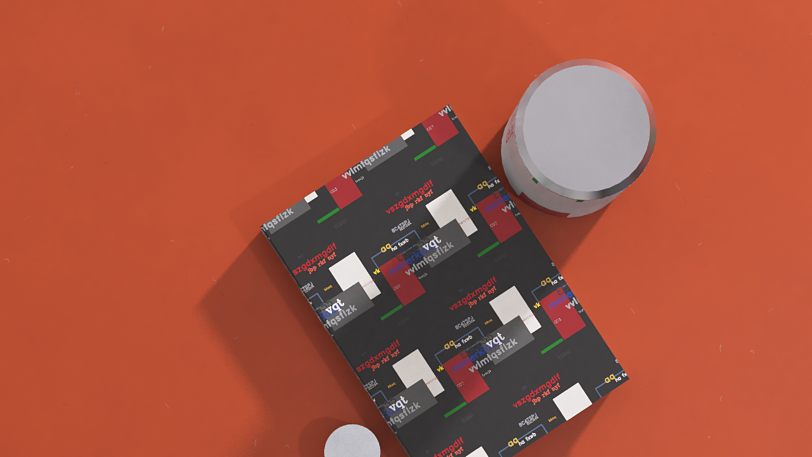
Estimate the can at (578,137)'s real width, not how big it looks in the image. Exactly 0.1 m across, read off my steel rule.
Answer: 0.1 m
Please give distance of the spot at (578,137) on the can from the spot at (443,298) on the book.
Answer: 0.18 m
